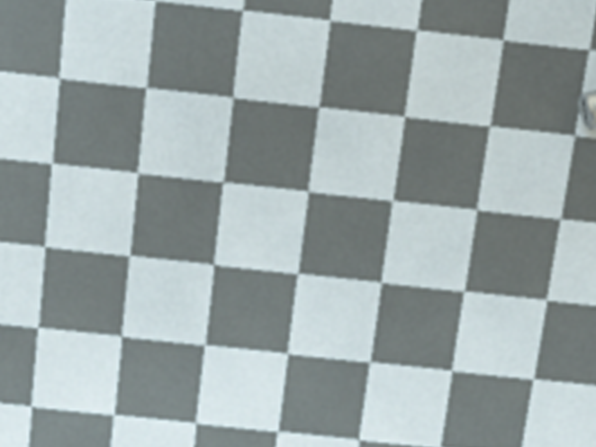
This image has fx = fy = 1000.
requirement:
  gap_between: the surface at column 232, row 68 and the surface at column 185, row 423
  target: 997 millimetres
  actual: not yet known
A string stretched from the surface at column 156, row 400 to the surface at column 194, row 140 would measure 42 millimetres.
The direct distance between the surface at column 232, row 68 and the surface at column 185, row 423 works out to 57 millimetres.
